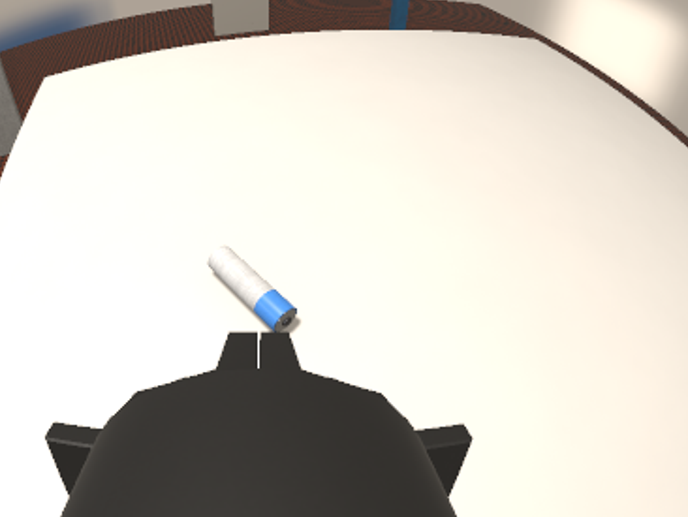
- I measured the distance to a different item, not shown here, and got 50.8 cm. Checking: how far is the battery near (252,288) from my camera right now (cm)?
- 17.7 cm.
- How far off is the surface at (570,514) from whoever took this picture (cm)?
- 13.5 cm.
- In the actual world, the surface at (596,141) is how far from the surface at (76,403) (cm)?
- 47.9 cm.
